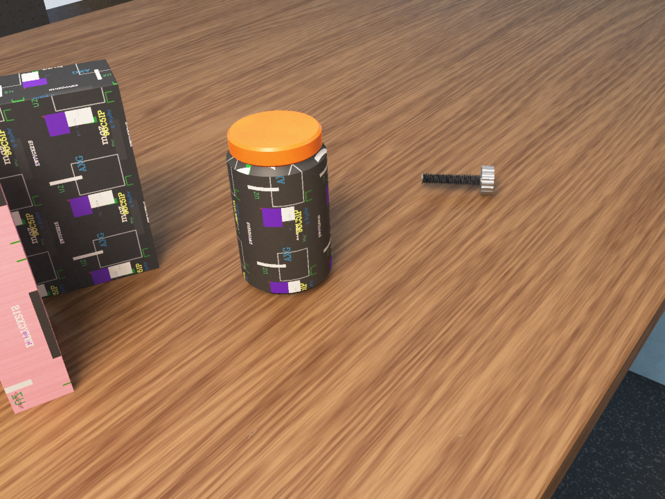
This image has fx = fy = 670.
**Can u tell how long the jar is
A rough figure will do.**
14 centimeters

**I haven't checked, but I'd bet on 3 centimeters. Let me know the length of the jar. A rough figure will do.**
14 centimeters

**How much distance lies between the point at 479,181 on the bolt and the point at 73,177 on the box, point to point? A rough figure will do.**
37 centimeters

